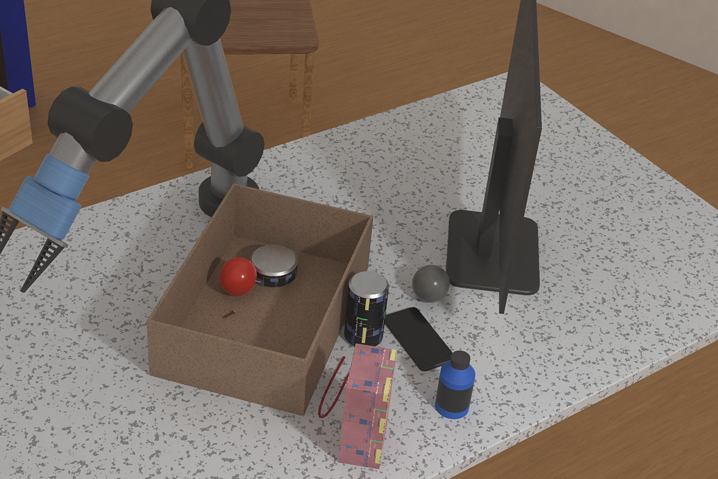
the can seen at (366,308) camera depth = 1.9 m
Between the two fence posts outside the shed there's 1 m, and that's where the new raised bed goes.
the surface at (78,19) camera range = 4.6 m
